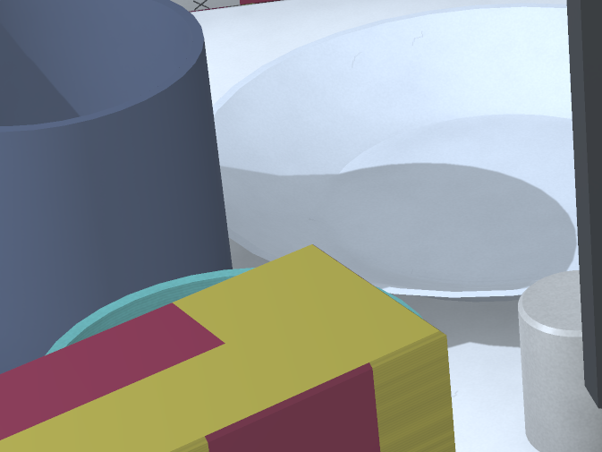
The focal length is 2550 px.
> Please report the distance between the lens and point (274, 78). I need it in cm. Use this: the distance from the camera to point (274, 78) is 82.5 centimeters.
82.5 cm.
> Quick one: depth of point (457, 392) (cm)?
69.8 cm.
